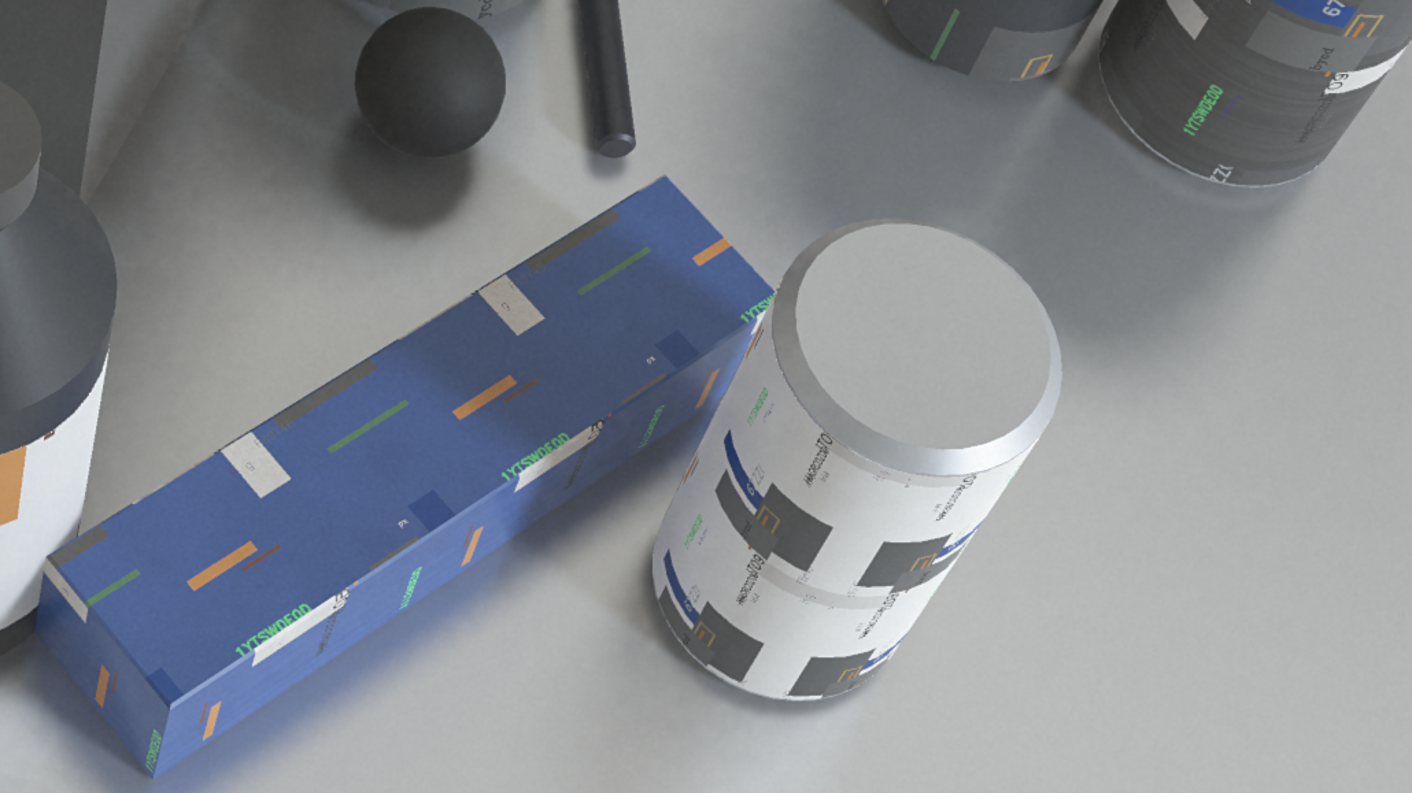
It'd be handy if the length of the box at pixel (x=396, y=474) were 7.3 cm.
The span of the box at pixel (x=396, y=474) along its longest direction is 19.7 cm.
